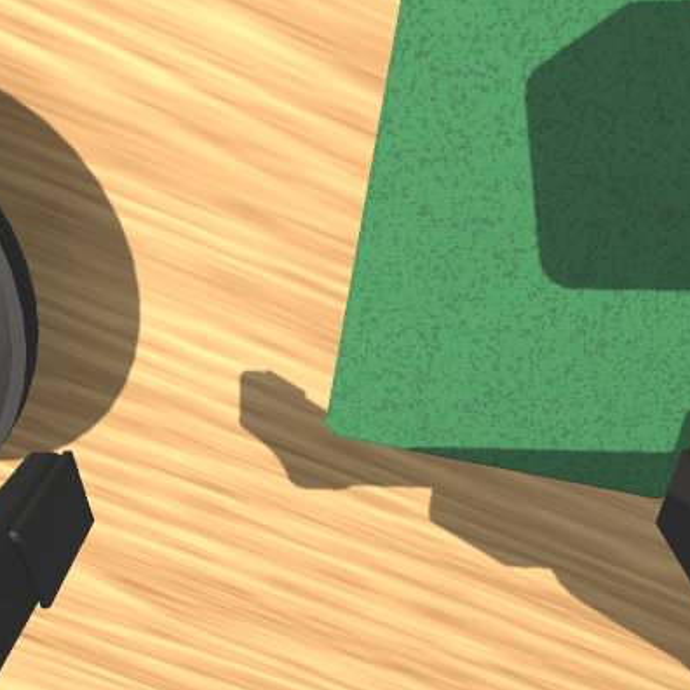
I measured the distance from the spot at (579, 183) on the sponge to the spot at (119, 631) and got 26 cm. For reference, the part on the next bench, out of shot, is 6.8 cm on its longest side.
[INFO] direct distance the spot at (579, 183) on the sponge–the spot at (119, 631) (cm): 26
